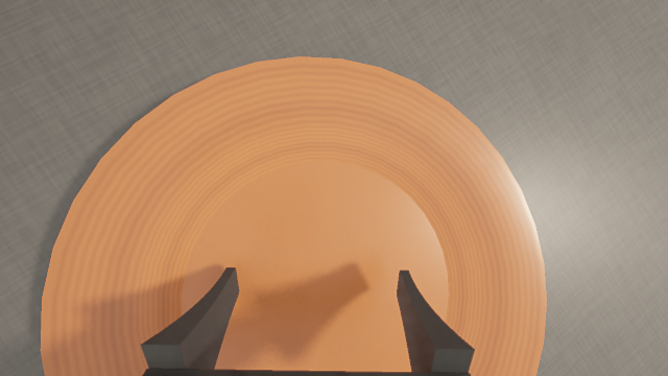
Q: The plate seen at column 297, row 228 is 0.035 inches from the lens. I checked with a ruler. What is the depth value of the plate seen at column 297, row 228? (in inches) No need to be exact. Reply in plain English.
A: I think there's been a mix-up: it looks like 6 inches, not 0.035 inches.
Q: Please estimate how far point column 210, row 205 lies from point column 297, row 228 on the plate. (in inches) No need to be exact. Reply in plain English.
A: My estimate is 2 inches.
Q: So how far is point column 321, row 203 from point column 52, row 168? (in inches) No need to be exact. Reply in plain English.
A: About 5 inches, straight-line.
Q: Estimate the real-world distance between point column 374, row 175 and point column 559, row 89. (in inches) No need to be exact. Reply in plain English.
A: That's roughly 6 inches.
